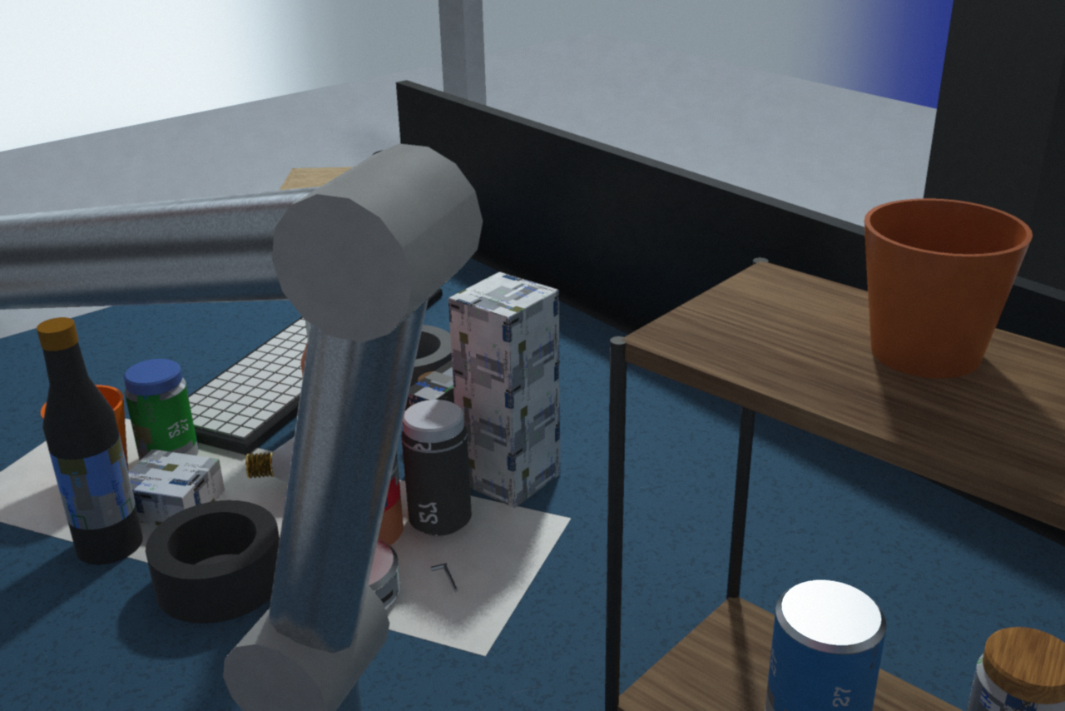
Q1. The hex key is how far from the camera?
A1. Around 98.7 cm

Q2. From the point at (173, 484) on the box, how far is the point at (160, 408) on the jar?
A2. Around 9 cm

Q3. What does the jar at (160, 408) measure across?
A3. Around 5.8 cm

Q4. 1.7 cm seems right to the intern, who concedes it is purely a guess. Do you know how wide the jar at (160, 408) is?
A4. Around 5.8 cm

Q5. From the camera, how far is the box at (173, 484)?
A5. Around 105.9 cm

